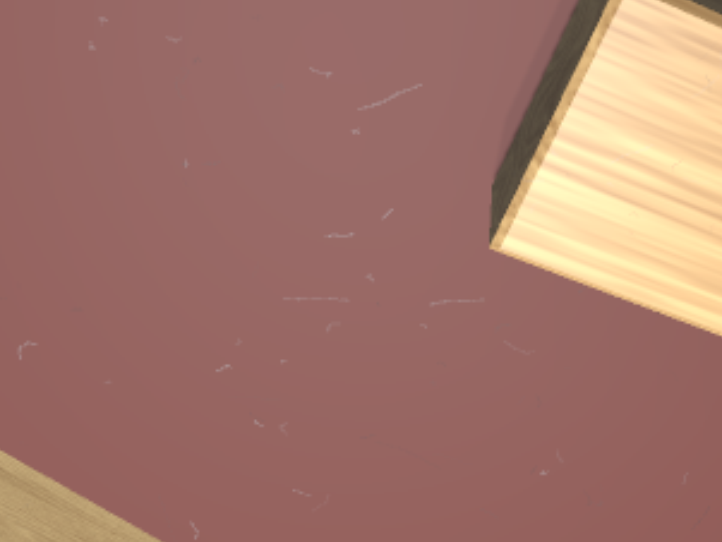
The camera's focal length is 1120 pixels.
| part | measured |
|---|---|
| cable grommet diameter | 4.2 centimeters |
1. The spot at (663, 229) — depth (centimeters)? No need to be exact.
18
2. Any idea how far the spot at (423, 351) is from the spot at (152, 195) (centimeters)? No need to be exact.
6
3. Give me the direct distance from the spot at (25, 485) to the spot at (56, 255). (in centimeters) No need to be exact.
107
